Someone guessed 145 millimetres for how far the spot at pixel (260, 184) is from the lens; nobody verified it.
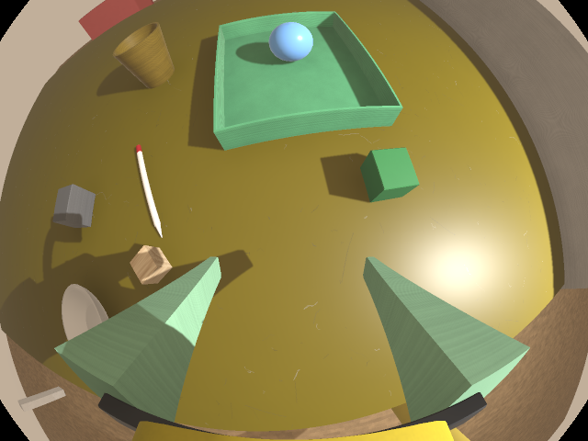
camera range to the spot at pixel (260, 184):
201 millimetres.
